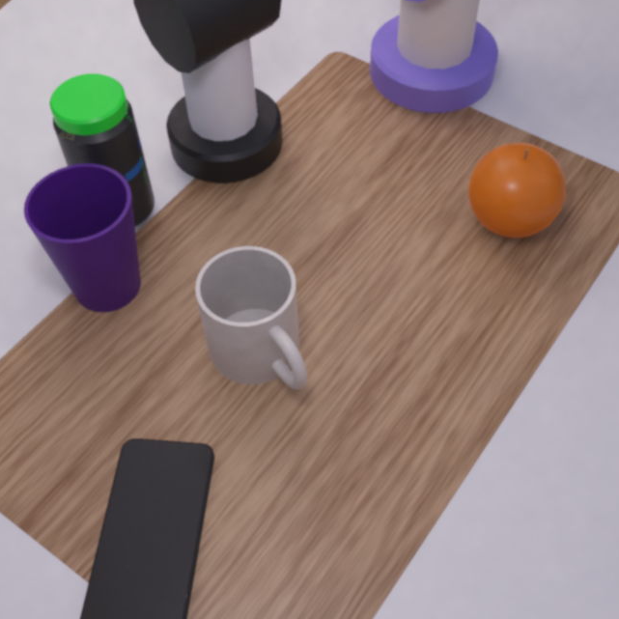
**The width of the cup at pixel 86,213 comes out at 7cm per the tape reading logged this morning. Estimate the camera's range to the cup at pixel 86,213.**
65.8cm.

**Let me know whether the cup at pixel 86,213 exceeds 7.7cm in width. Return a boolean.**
false

